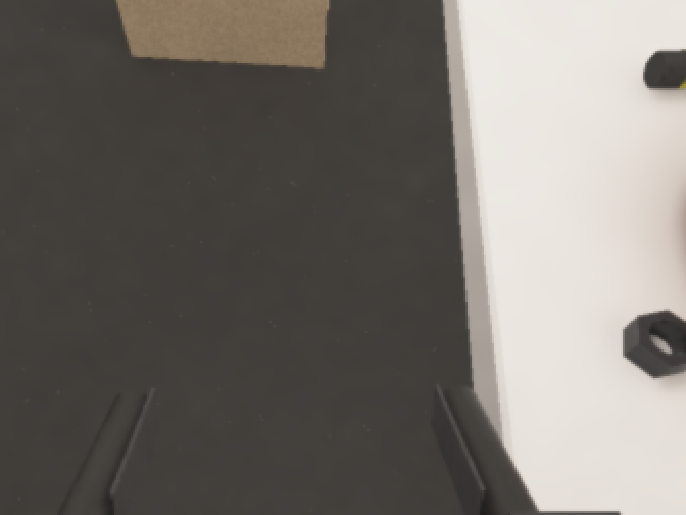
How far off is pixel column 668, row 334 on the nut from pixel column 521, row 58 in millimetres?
160 millimetres

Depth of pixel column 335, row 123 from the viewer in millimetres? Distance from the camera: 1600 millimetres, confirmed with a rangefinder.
1600 millimetres

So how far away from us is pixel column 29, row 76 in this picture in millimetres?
1637 millimetres

